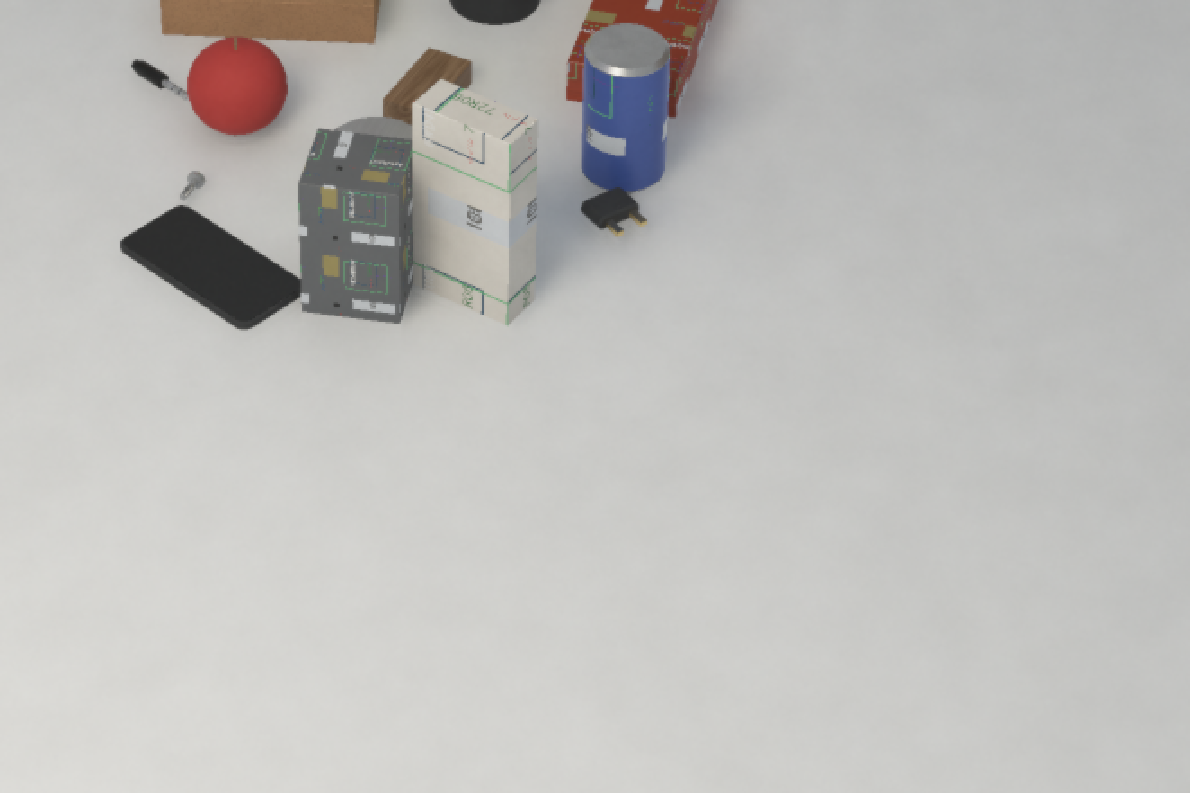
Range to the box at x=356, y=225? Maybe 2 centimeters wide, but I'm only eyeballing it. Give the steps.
Physical size ~ 8.2 cm
Edges: (301, 226), (412, 226)
Apparent size = 412 - 301 = 111 px
Focal length ~ 3950 px
Distance = focal length * physical size / apparent size = 3950 * 8.2 / 111 = 291.8 cm
